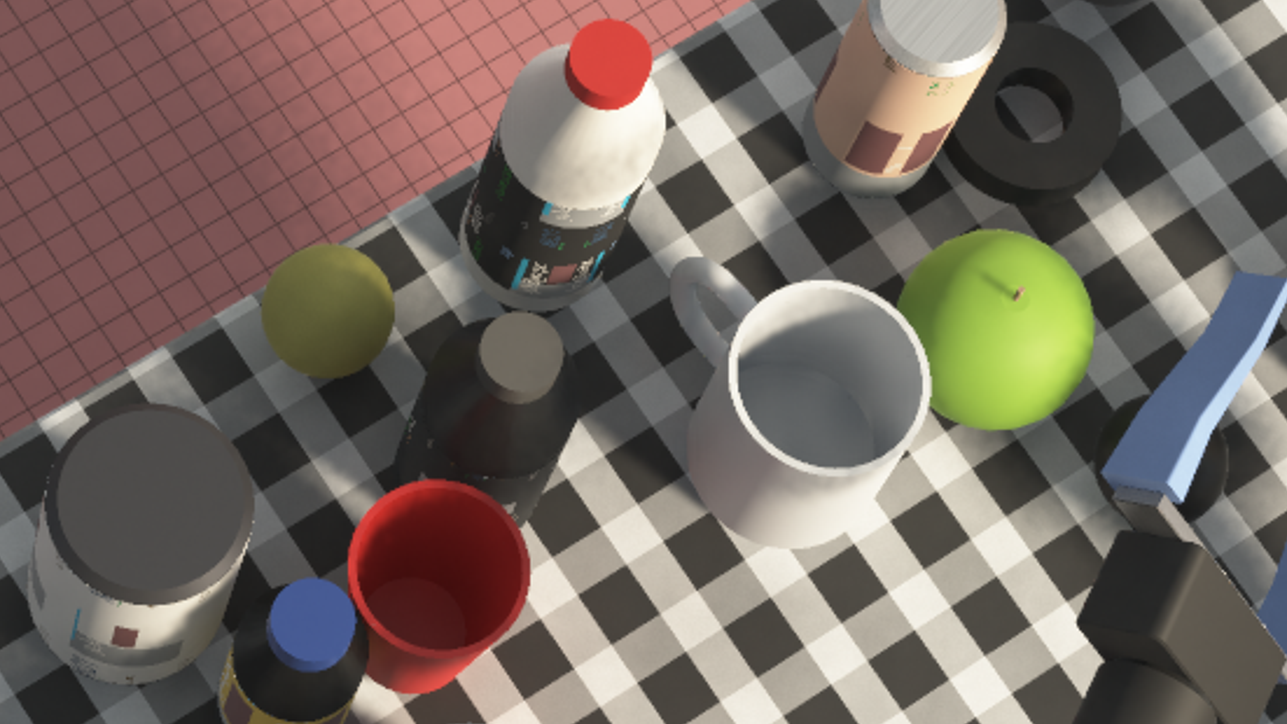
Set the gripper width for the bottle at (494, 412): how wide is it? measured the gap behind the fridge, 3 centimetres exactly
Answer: 5 centimetres
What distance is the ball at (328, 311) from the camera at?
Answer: 193 centimetres
